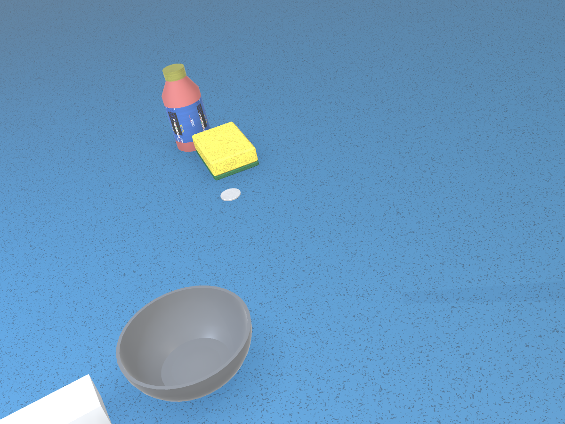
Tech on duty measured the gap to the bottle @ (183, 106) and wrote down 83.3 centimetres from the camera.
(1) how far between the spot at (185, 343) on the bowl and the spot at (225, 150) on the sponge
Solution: 31.3 centimetres
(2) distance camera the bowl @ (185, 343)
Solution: 55.8 centimetres
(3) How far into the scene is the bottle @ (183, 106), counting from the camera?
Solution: 83.3 centimetres
